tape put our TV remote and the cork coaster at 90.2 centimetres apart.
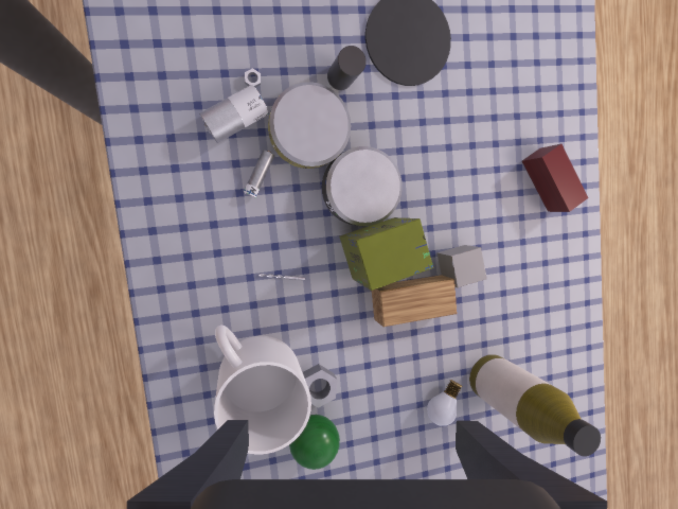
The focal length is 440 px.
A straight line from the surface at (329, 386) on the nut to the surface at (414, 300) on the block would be 13.7 centimetres long.
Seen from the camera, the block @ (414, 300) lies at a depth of 49 centimetres.
